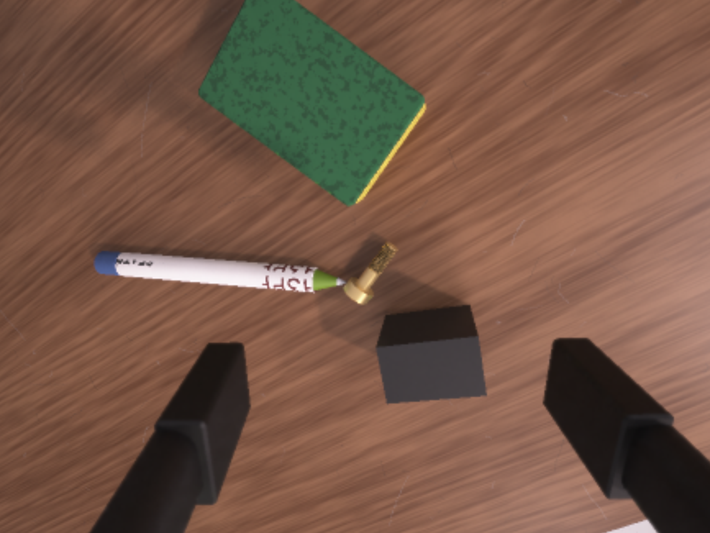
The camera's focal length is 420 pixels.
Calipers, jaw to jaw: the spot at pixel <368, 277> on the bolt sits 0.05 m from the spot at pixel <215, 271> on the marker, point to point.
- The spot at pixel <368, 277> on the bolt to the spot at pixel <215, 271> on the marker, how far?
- 0.05 m
